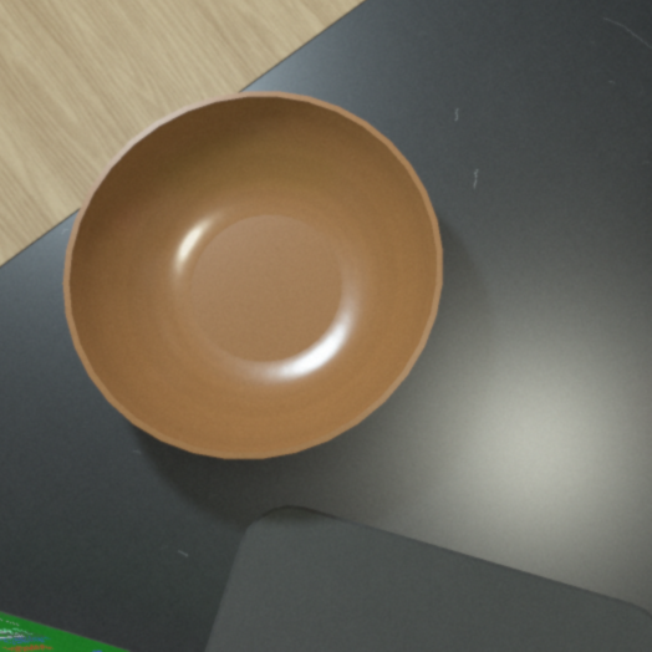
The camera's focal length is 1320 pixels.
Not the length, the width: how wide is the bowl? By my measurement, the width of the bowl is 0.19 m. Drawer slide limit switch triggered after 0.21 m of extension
0.19 m wide.
